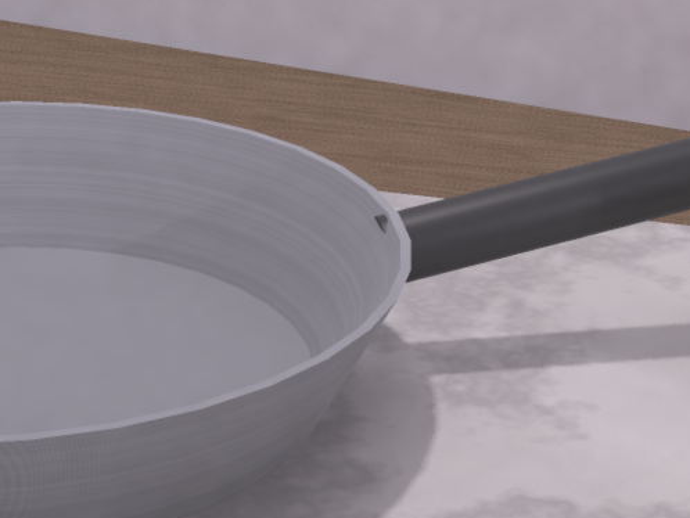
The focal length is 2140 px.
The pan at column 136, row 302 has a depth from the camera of 26 inches.
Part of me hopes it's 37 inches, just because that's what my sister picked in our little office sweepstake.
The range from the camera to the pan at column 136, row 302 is 26 inches.
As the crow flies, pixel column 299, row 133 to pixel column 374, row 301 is 117 inches.
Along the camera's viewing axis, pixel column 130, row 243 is 28 inches out.
